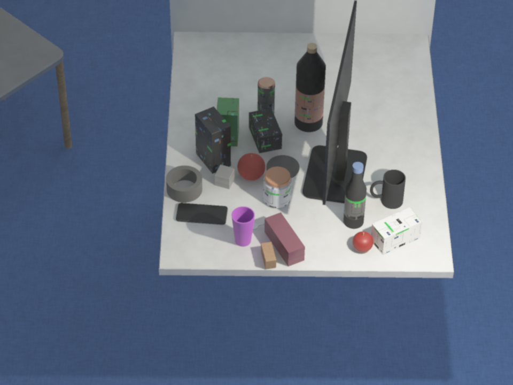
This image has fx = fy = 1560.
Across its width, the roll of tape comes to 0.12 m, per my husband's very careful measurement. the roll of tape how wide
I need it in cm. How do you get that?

Actual size = 12.0 cm, as given
No estimate is needed, so the answer is 12.0 cm.
